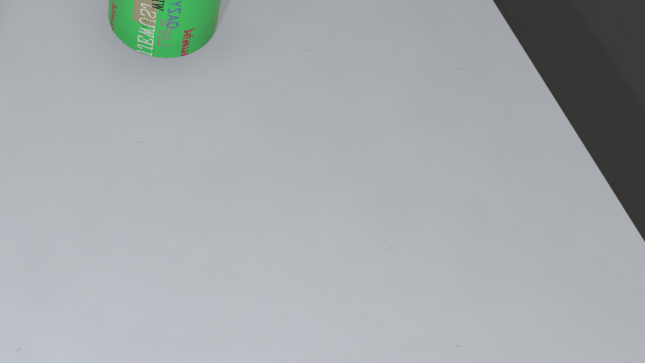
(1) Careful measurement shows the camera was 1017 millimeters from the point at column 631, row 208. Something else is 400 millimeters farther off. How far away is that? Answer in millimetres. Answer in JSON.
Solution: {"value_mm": 1417}
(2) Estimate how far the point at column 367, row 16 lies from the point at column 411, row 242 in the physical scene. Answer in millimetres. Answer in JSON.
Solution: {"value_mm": 169}
